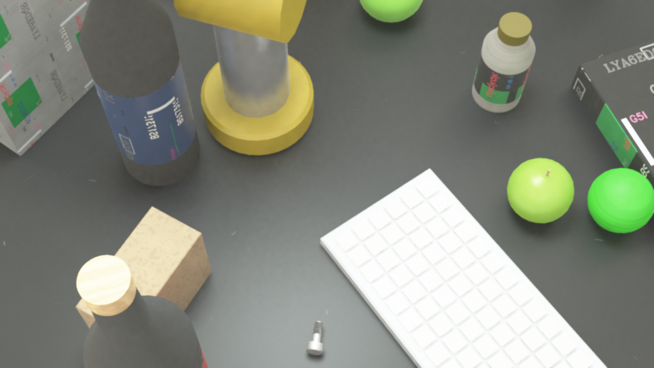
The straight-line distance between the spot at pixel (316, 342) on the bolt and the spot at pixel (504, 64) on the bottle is 31.6 centimeters.
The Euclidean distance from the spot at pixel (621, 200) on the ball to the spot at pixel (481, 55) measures 19.3 centimeters.
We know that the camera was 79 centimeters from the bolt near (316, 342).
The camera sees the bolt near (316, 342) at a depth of 79 centimeters.
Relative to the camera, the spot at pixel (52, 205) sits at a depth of 87.2 centimeters.
